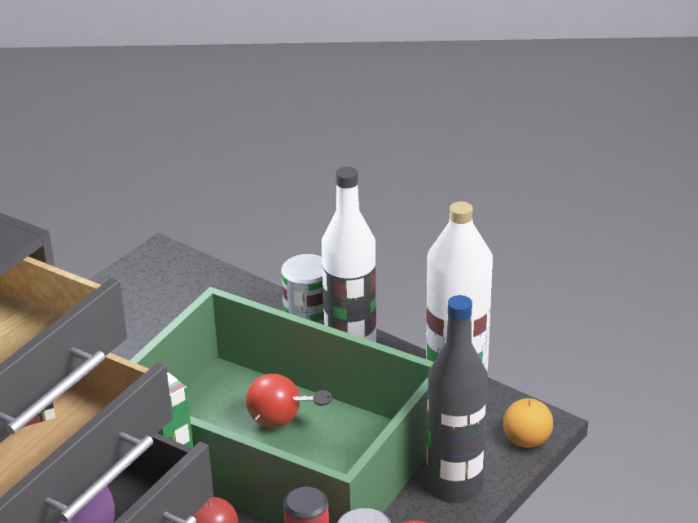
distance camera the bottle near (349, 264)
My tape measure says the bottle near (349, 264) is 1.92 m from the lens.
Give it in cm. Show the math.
Depth = 192.0 cm (your figure)
So the depth is 192.0 cm.
